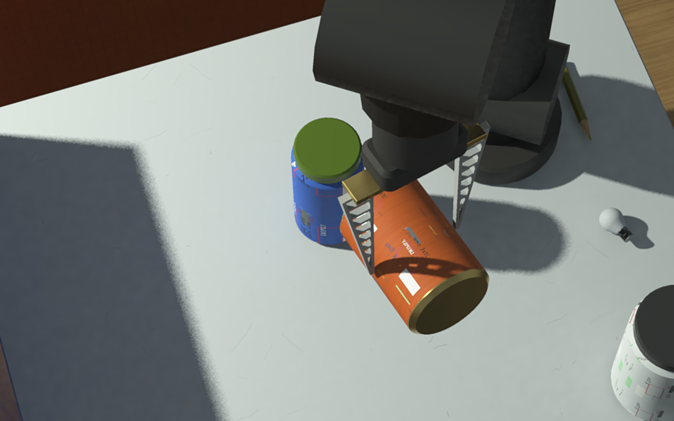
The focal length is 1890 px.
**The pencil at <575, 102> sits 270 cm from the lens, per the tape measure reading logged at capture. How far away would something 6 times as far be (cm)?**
1620 cm.

